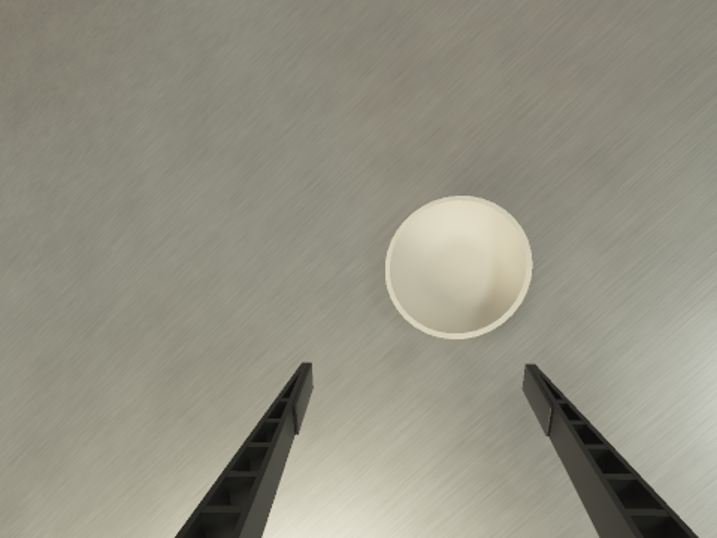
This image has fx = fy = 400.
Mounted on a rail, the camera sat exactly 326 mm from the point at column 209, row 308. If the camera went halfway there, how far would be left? Going by the figure you gave, it's 163 mm.
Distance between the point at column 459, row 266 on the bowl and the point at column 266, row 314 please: It comes to 147 mm.
